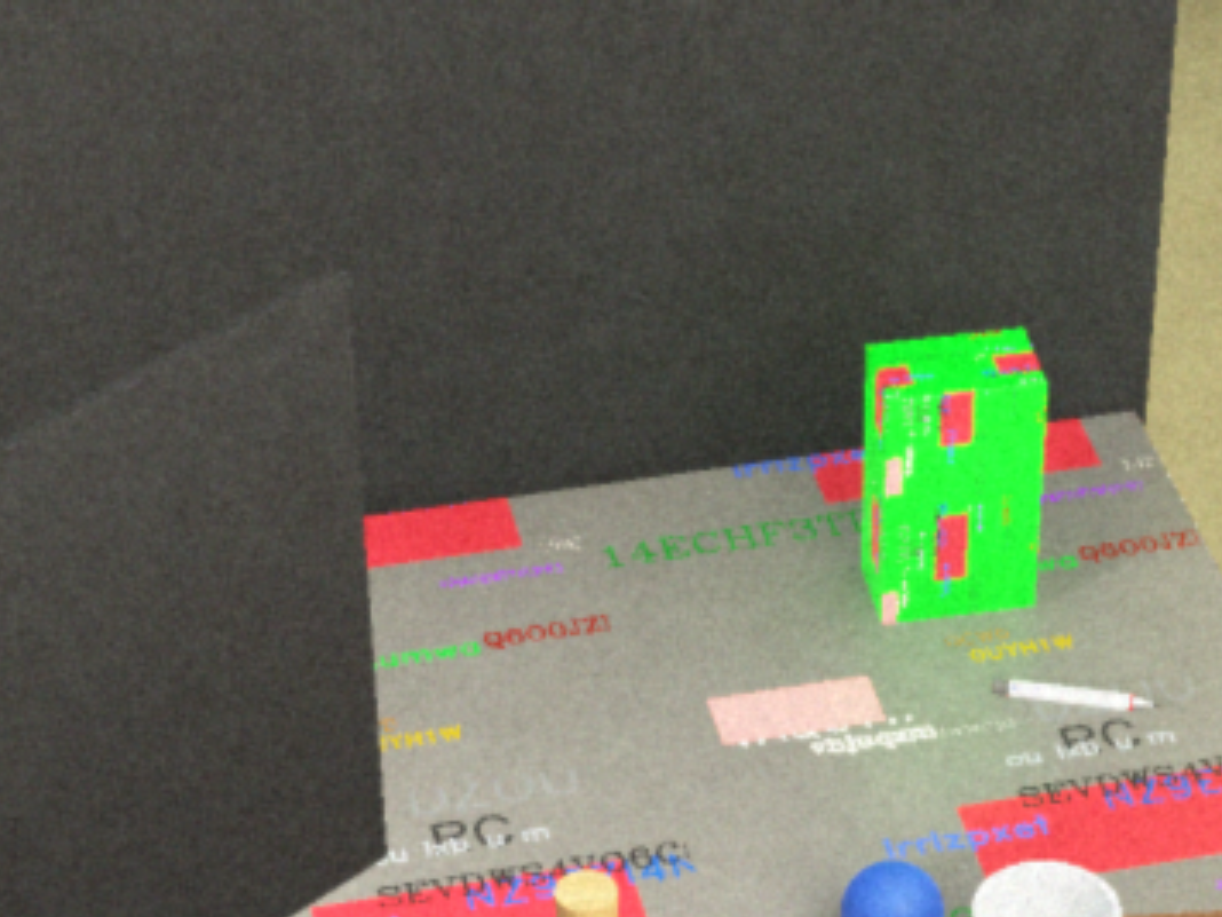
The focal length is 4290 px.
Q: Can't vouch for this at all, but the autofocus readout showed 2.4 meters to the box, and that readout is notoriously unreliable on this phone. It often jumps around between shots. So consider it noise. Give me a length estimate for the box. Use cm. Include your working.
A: Depth: about 255.2 cm
Opposite edges: (954, 338), (954, 613)
Apparent span = 613 - 338 = 275 px
Actual span = depth * apparent span / focal length = 255.2 * 275 / 4290 = 16.4 cm
